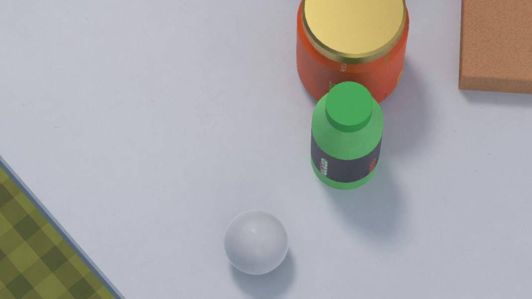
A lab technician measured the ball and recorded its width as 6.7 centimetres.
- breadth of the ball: 6.7 centimetres
